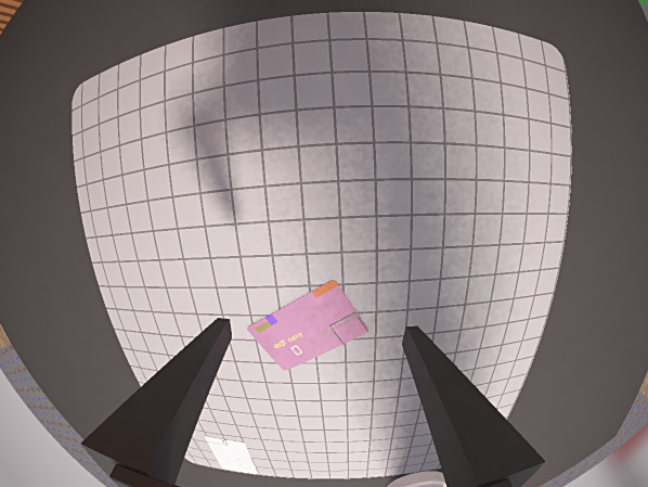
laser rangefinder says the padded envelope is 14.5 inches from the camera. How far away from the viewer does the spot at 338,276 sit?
8.1 inches
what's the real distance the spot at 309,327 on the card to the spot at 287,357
1.5 inches
